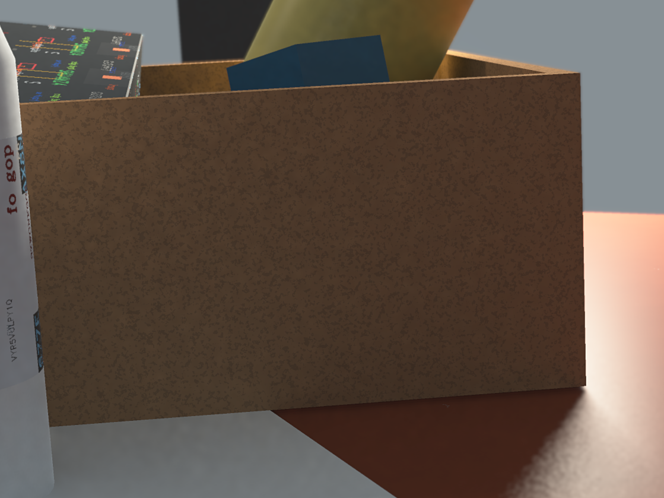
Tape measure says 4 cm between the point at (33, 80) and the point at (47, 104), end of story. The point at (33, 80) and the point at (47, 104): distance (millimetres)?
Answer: 40 mm
